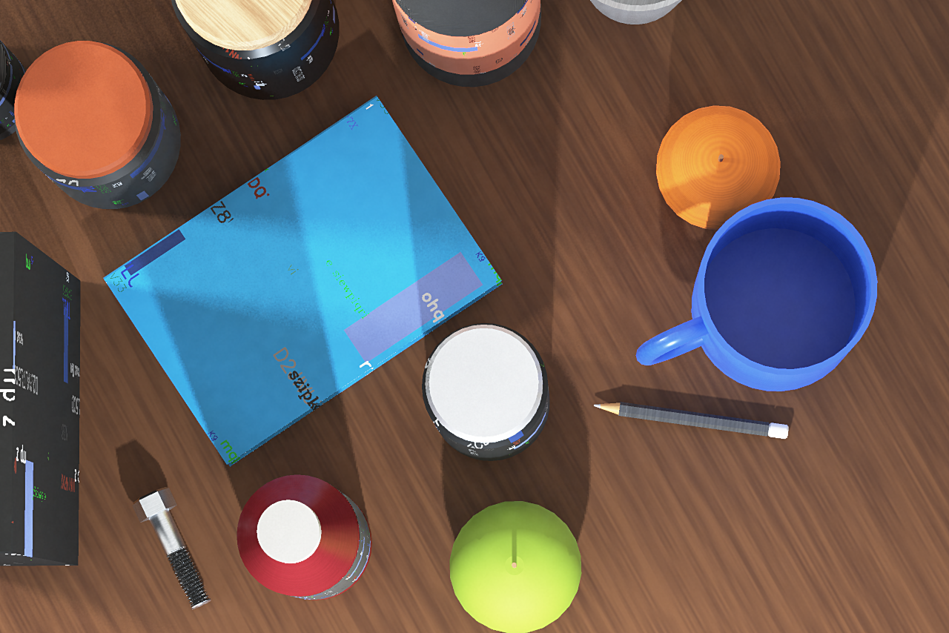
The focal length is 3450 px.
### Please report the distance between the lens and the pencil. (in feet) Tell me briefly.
6 feet from the camera.

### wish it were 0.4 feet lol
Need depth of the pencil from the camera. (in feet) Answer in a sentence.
That's 6 feet.

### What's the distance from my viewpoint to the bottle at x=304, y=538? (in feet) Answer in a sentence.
Its depth is about 5.4 feet.

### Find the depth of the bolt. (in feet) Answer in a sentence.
I'd say 6 feet.

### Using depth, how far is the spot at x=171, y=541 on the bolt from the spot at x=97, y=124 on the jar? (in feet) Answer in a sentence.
They're about 0.8 feet apart.

